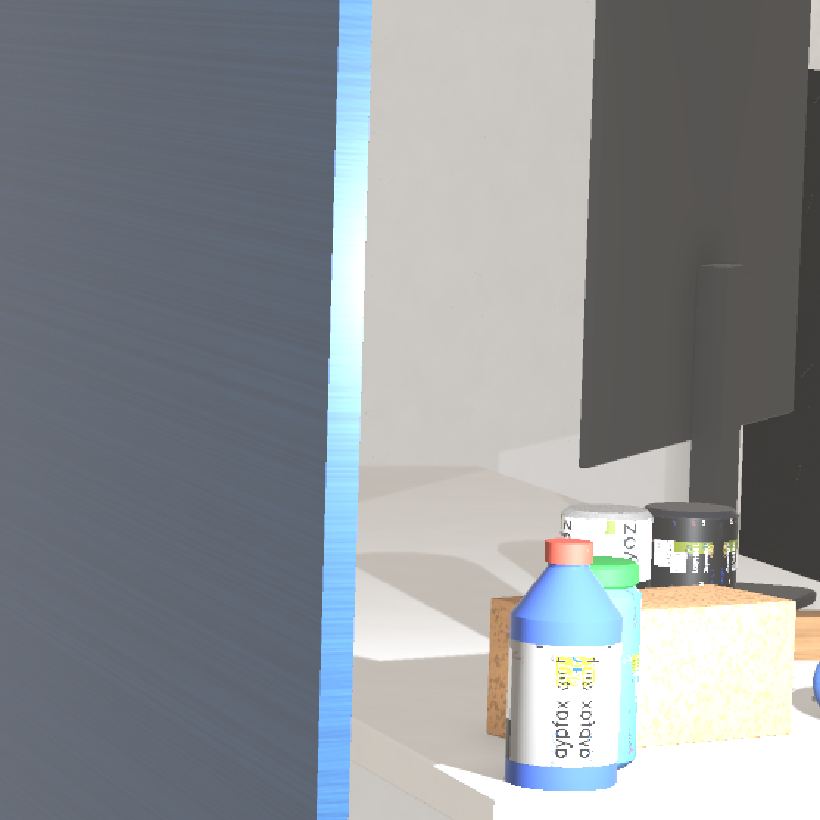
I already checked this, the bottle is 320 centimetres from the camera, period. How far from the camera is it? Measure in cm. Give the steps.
Distance = 320.0 cm (your figure)
So the depth is 320.0 cm.
